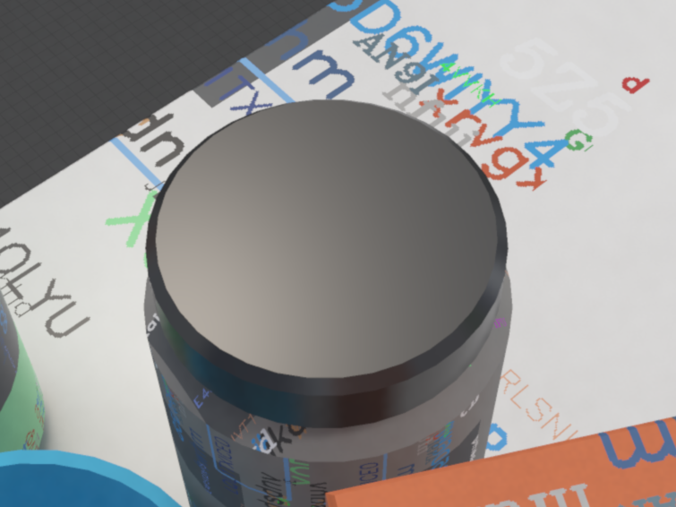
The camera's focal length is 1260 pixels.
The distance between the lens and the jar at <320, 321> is 20 centimetres.
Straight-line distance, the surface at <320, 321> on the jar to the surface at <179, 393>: 3 centimetres.
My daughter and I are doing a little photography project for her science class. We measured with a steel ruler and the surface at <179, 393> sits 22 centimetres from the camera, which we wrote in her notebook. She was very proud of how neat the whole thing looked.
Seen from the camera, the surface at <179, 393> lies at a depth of 22 centimetres.
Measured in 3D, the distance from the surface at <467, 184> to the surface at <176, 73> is 110 centimetres.
